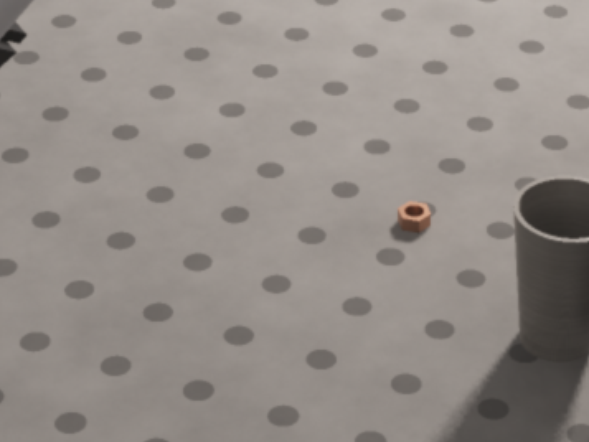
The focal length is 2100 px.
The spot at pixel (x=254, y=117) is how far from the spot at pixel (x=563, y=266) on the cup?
About 0.34 meters
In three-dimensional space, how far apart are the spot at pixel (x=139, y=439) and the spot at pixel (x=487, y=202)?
About 0.32 meters
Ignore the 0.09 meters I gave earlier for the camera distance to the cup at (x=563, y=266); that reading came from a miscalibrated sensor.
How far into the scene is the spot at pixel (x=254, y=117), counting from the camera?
About 1.48 meters
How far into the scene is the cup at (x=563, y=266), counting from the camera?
About 1.21 meters
